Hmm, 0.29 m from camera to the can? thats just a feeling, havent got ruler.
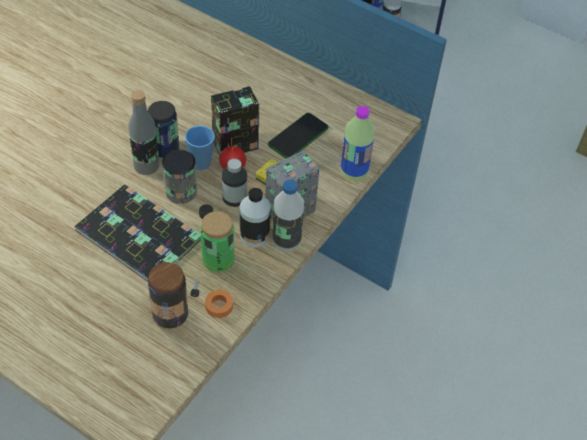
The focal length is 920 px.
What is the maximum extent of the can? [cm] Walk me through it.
Distance from the camera: about 208.5 cm
Endpoints: (178, 149), (181, 202)
Size in pixels = sqrt((181 - 178)^2 + (202 - 149)^2) = 53 px
Physical size = distance from the camera * size in pixels / focal length = 208.5 * 53 / 920 = 12.0 cm
